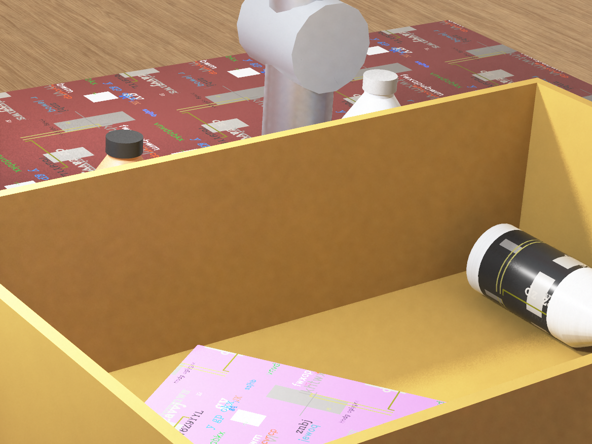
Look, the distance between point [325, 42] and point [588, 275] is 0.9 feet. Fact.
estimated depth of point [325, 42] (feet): 4.3
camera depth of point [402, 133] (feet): 3.9
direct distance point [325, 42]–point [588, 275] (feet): 0.9
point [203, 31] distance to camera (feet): 12.1
